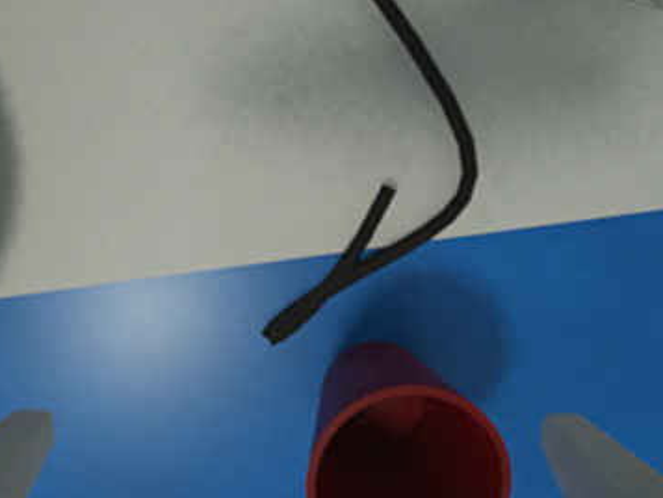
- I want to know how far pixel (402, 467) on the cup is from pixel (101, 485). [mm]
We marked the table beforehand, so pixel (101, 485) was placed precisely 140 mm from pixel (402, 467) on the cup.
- I get 140 mm.
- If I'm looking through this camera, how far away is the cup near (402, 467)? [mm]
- Depth: 336 mm.
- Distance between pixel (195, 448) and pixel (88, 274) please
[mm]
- I get 95 mm.
